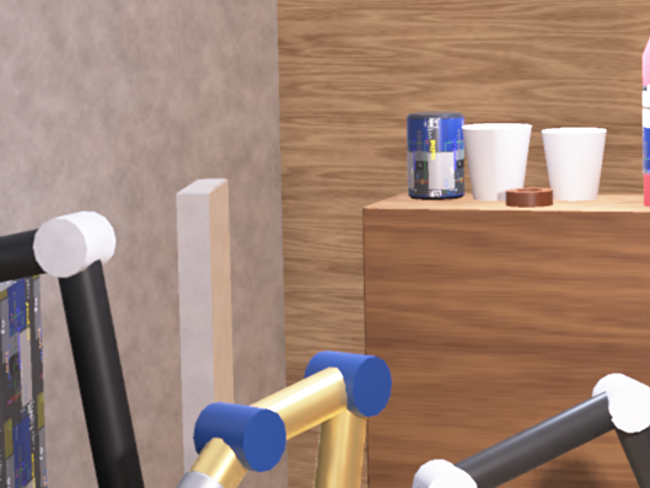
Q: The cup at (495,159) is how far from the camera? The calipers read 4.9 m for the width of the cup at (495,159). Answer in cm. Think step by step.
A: 4.9 m can't be right, so I'll go by the picture.
Actual size ≈ 7.4 cm
Opposite edges: (468, 162), (526, 162)
Size in pixels = 526 − 468 = 58 px
Focal length ≈ 2730 px
Distance from the camera = focal length × actual size ÷ size in pixels = 2730 × 7.4 ÷ 58 = 348.3 cm
